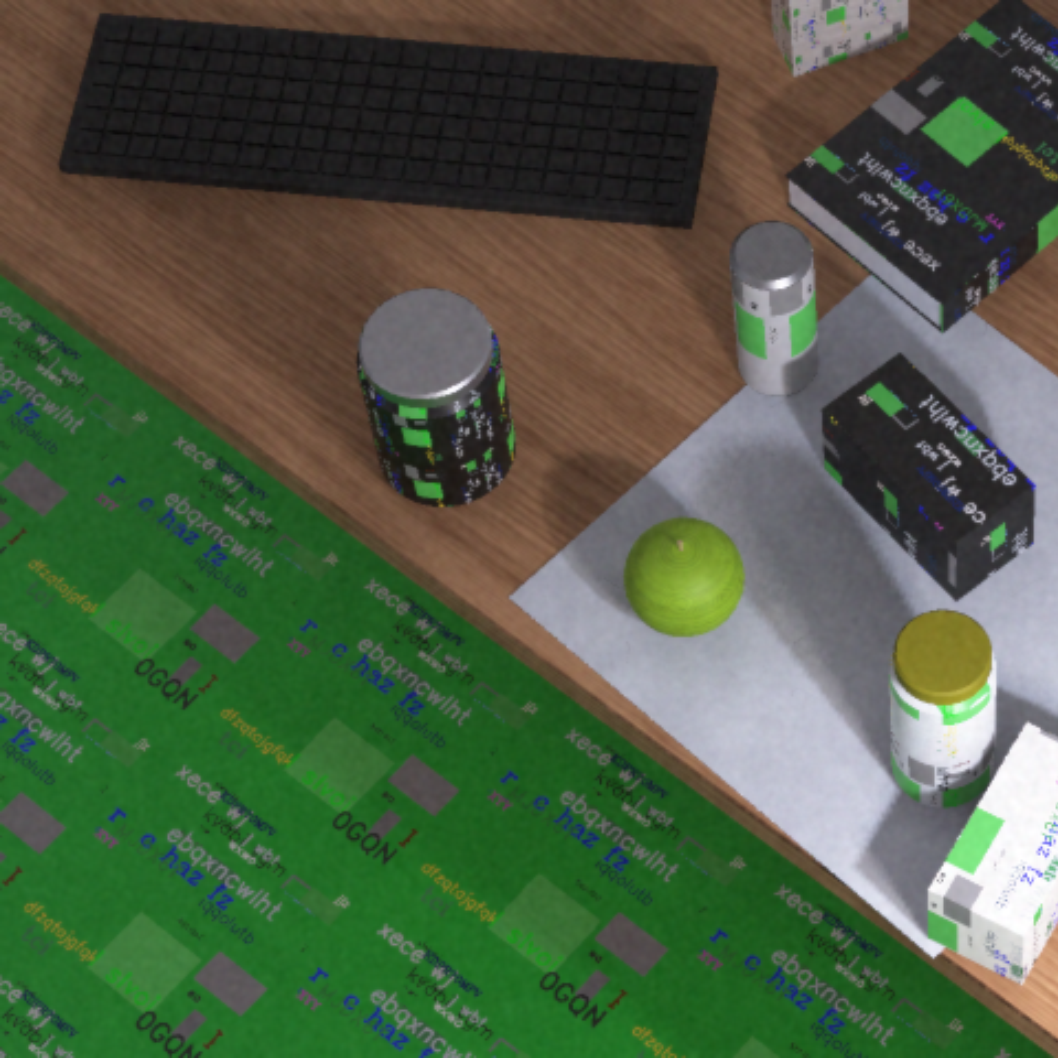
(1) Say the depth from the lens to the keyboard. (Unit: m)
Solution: Looks like 2.66 m.
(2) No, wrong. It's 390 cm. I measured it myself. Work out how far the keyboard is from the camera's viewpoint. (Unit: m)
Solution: 3.9 m.
